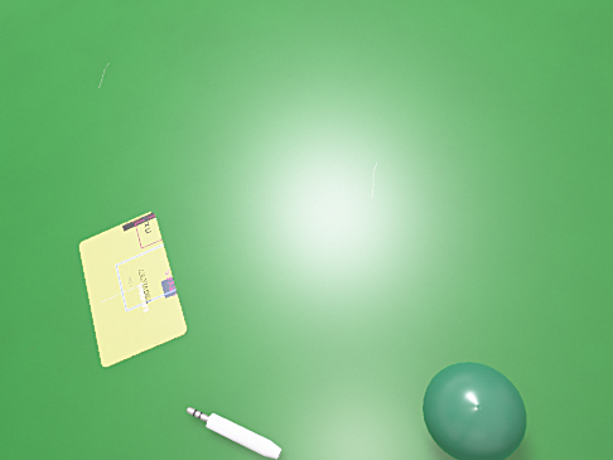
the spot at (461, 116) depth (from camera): 12.7 inches
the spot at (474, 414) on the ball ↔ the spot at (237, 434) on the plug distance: 4.5 inches
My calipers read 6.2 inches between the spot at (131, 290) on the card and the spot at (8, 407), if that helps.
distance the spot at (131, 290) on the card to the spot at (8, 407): 6.2 inches
